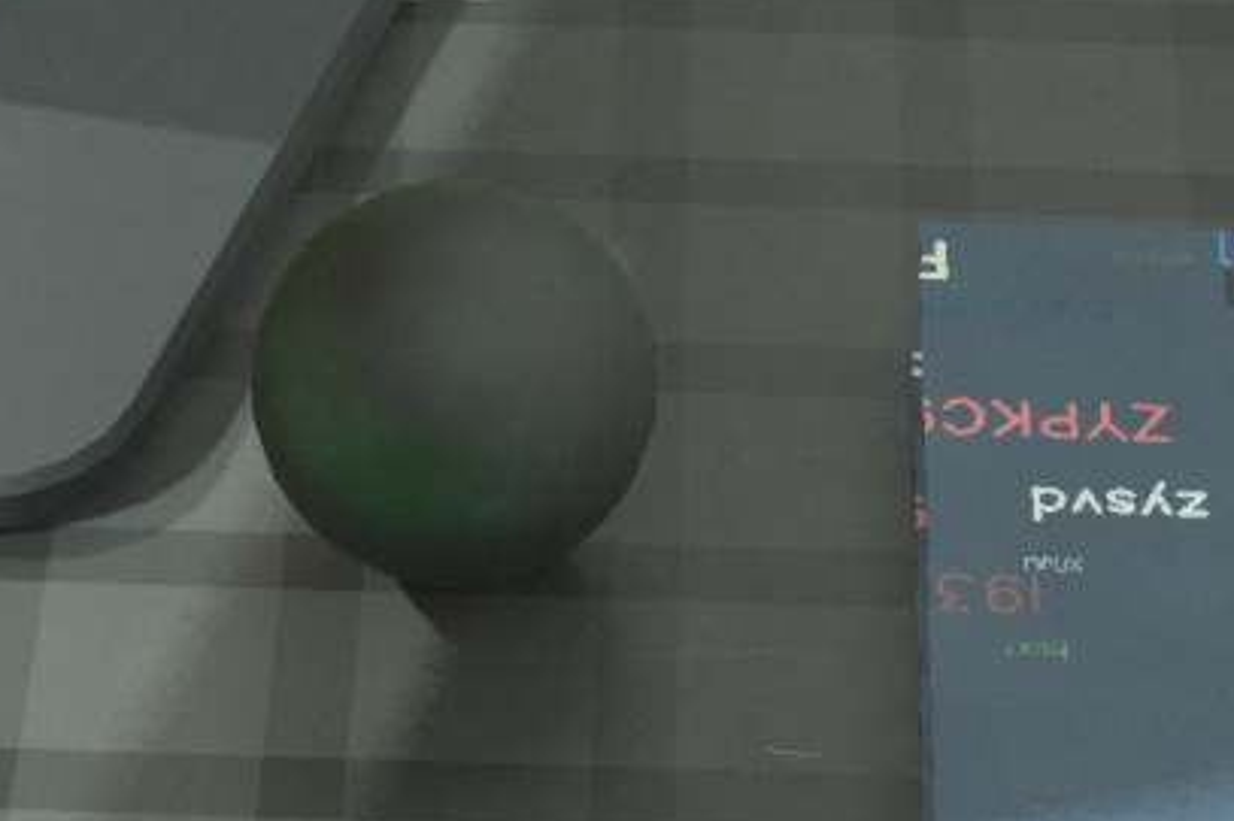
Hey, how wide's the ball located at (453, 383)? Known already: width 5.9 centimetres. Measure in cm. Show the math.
Physical size = 5.9 cm (given)
So the width is 5.9 cm.
